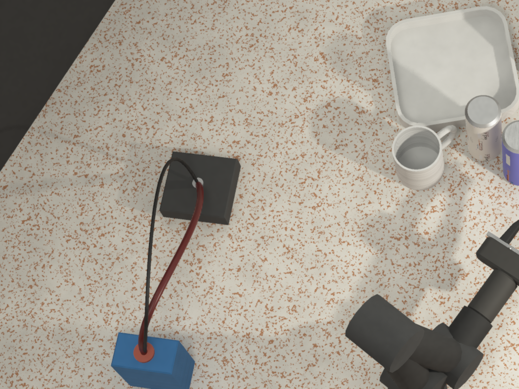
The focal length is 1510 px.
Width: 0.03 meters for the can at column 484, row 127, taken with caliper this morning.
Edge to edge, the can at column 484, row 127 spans 0.03 meters.
